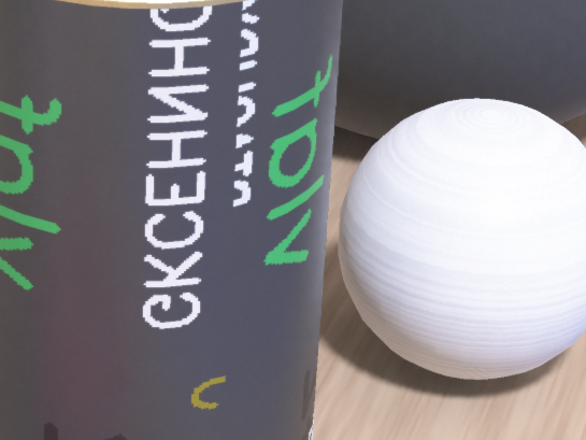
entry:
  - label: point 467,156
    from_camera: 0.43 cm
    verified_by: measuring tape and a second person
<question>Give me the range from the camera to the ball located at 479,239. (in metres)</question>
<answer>0.422 metres</answer>
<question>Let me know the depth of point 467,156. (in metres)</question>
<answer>It looks closer to 0.427 metres, so I'd double-check that 0.43 cm.</answer>
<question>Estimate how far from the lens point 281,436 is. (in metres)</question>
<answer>0.379 metres</answer>
